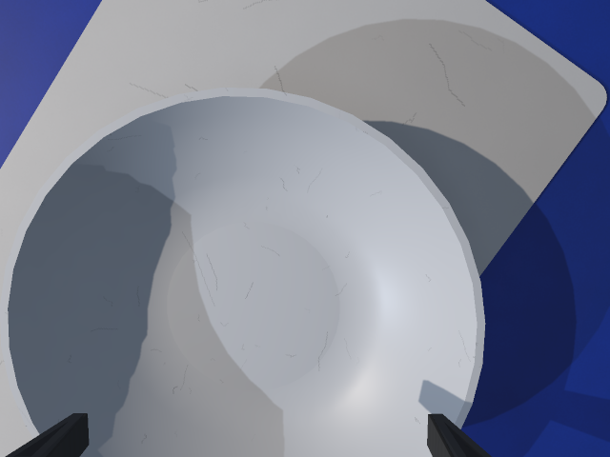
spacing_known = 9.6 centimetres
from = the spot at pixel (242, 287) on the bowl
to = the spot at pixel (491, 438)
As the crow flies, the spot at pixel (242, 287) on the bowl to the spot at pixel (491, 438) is 9.6 centimetres.
